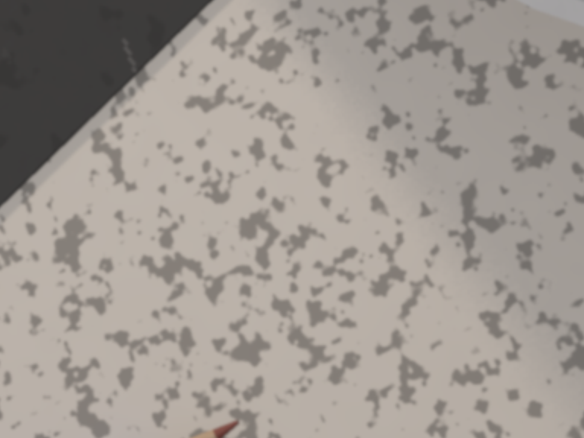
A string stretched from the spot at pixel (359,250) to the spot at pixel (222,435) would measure 43 millimeters.
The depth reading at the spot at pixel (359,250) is 135 millimeters.
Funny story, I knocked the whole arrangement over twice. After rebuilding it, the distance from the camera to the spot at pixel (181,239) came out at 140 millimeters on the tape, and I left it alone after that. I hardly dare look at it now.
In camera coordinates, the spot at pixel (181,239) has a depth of 140 millimeters.
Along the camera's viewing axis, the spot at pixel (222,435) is 131 millimeters out.
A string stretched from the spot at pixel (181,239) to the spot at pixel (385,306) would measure 40 millimeters.
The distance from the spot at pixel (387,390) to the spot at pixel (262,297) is 28 millimeters.
